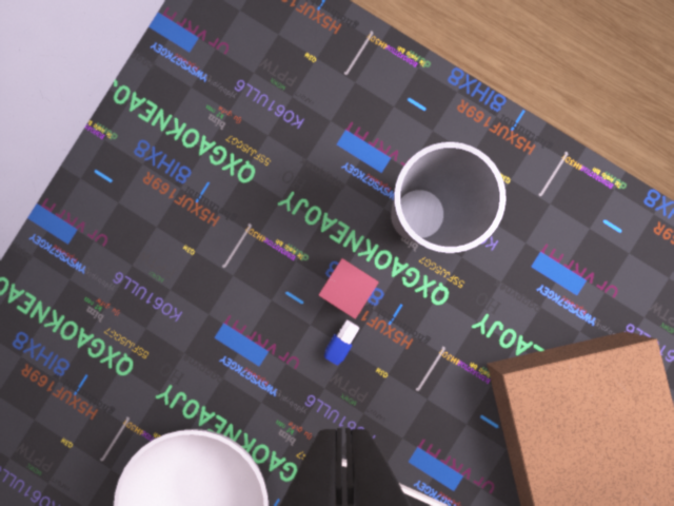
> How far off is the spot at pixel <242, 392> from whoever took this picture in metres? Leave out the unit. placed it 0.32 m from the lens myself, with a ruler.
0.32
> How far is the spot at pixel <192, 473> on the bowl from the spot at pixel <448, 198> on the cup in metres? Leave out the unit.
0.305
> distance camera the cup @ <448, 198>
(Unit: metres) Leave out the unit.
0.299
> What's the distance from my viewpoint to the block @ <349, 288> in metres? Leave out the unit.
0.287
